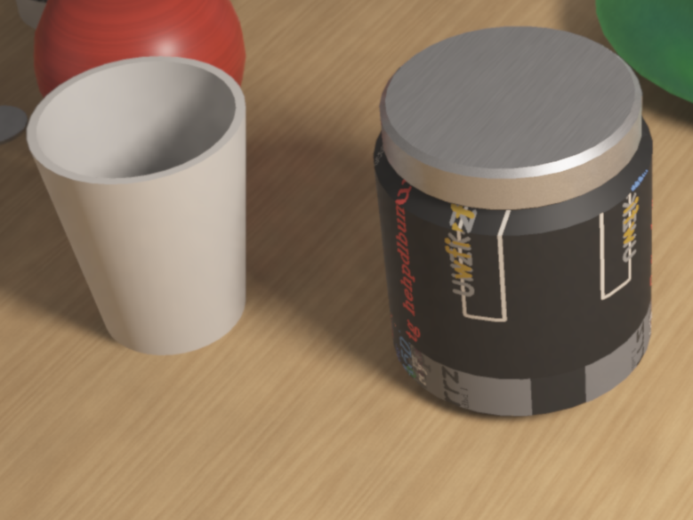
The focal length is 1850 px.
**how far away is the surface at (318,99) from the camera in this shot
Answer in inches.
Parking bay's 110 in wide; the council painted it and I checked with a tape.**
approx. 28.8 in

